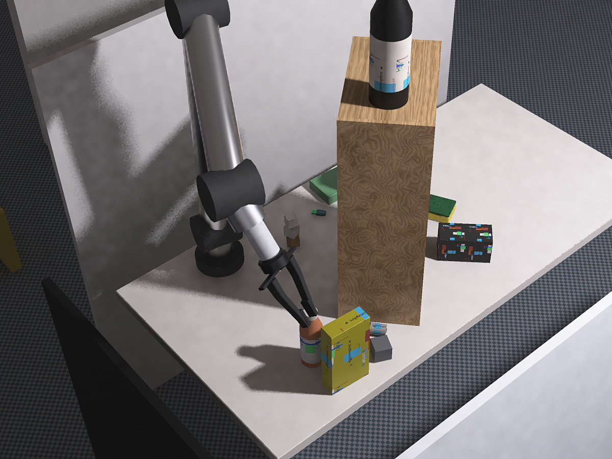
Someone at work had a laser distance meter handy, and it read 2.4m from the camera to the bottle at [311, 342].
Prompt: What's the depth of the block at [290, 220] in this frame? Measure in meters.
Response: 2.72m

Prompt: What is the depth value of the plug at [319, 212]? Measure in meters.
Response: 2.86m

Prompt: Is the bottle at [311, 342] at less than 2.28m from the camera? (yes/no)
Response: no

